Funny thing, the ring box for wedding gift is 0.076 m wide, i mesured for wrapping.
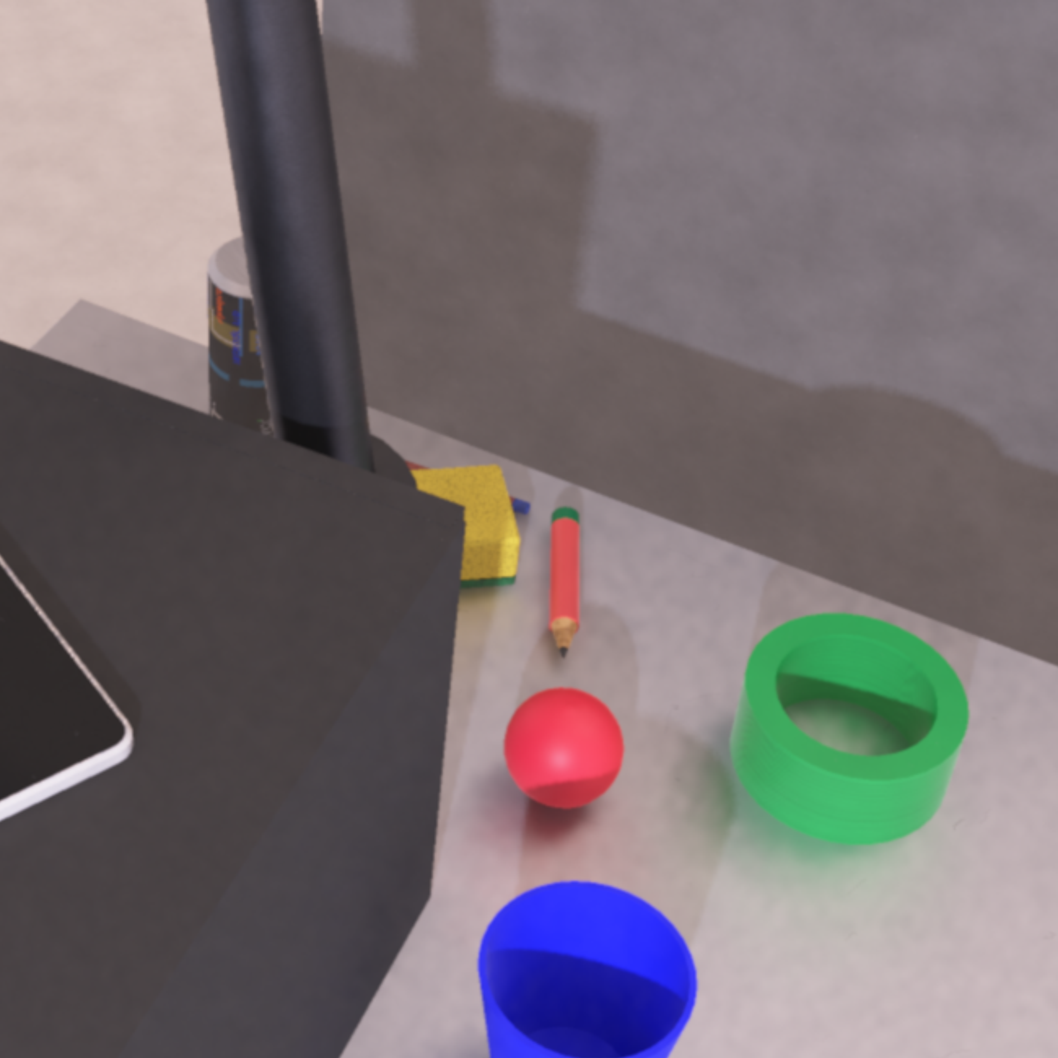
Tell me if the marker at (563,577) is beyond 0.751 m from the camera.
Yes.
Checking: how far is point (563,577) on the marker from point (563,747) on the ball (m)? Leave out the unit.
0.148
